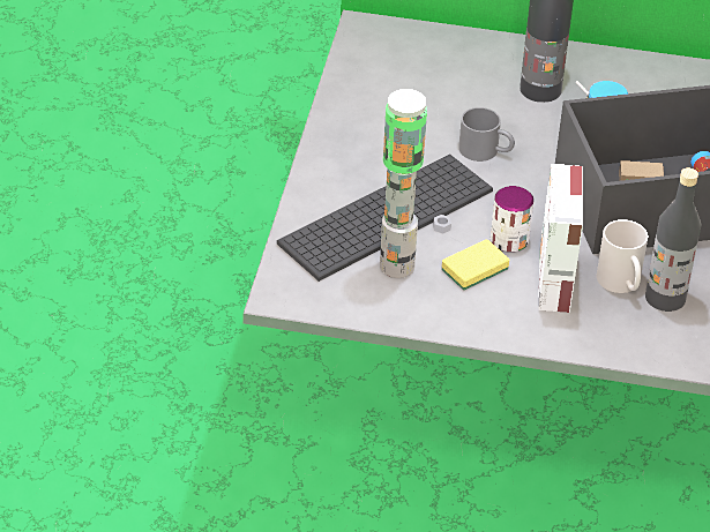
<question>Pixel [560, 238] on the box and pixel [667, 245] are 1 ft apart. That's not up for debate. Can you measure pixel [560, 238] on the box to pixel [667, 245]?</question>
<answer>1 ft</answer>
